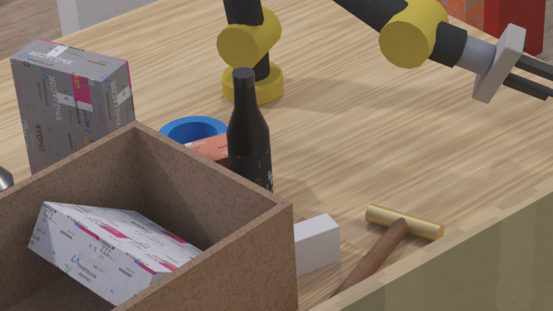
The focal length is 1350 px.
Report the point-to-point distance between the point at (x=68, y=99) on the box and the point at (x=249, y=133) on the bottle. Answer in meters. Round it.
approximately 0.3 m

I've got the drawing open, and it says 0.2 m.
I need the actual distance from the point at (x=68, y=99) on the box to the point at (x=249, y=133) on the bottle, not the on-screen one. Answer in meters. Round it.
0.2 m

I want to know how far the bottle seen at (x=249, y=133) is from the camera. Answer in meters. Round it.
approximately 1.4 m

